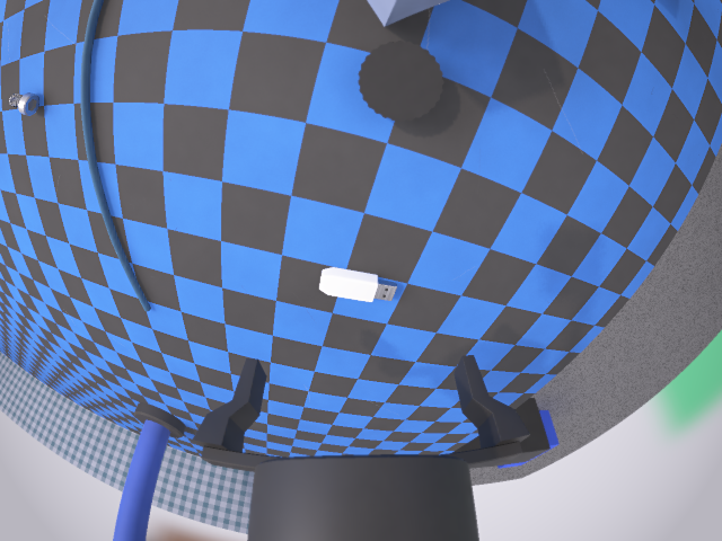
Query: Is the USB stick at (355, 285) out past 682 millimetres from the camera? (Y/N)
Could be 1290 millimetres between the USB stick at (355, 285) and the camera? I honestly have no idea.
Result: N
